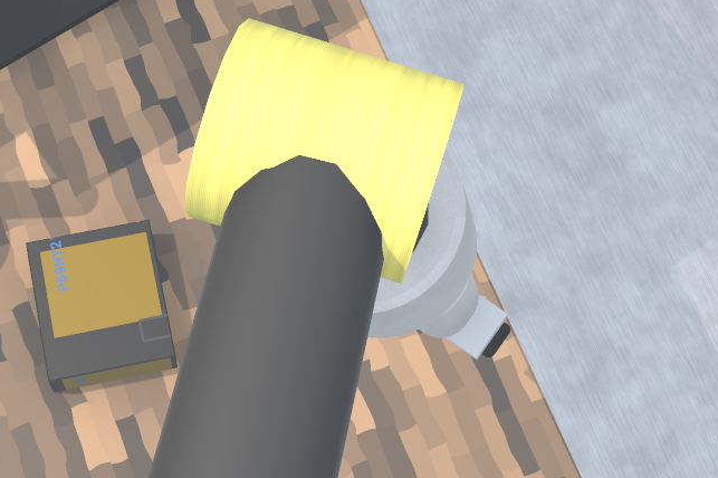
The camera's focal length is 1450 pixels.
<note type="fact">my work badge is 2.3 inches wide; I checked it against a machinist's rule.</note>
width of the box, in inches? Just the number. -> 2.8
